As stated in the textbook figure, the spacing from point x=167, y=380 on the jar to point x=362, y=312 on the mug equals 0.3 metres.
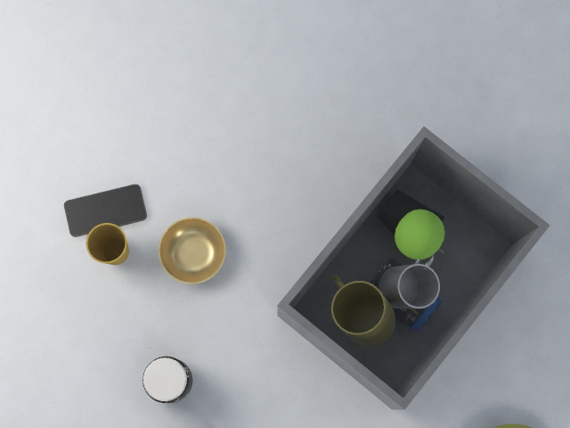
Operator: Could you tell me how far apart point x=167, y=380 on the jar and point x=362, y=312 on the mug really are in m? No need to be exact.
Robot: 0.3 metres.
